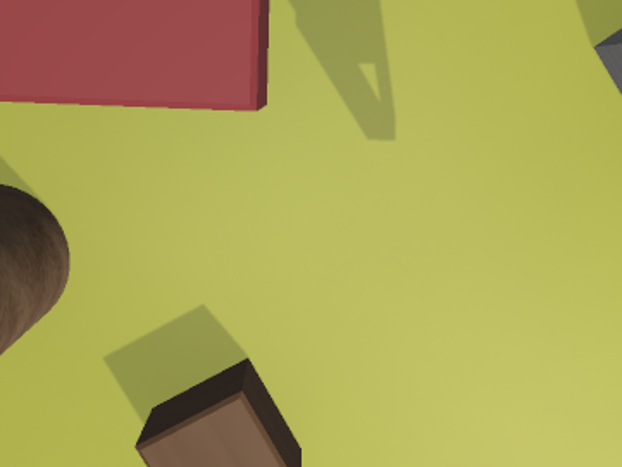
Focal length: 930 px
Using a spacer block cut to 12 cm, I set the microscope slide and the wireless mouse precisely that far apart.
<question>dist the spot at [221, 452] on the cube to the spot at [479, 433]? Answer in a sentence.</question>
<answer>Measured in 3D, the distance from the spot at [221, 452] on the cube to the spot at [479, 433] is 7.5 cm.</answer>
